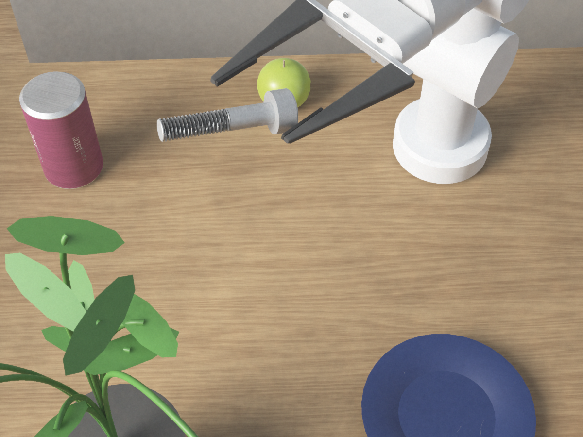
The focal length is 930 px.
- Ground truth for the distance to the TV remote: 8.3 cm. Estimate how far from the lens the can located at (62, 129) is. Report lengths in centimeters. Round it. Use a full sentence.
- The range from the camera to the can located at (62, 129) is 94 cm.
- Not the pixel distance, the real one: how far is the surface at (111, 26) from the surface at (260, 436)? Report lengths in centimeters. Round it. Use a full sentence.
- The segment joining the surface at (111, 26) and the surface at (260, 436) has a length of 75 cm.
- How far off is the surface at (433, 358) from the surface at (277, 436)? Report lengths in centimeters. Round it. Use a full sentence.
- Taking depth into account, the surface at (277, 436) and the surface at (433, 358) are 17 cm apart.
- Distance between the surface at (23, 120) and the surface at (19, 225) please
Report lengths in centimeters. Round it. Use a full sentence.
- Between the surface at (23, 120) and the surface at (19, 225), the distance is 60 cm.
